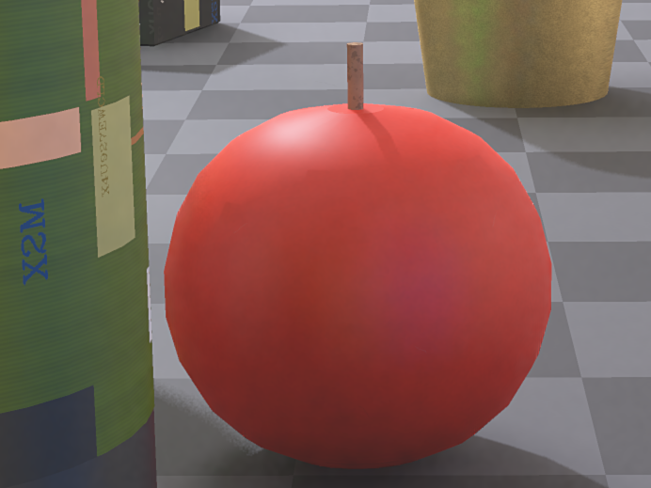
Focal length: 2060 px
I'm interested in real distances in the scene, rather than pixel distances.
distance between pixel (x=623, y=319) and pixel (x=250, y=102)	25 centimeters
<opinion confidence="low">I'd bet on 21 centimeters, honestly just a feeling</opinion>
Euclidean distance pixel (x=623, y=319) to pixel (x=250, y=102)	25 centimeters
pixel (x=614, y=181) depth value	52 centimeters
